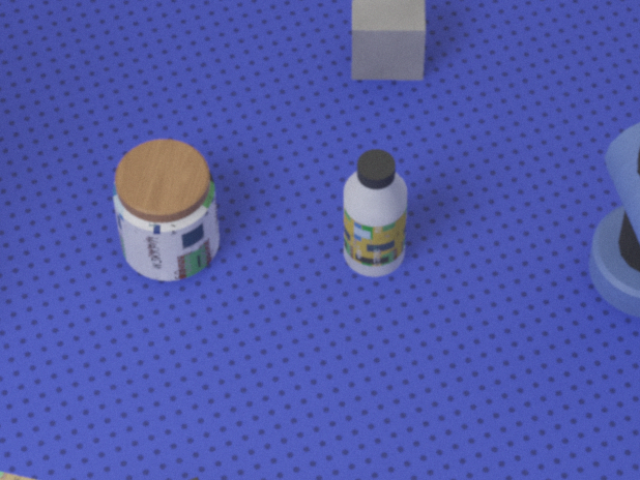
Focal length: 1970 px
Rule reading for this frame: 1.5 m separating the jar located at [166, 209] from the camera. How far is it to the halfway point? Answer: 0.75 m
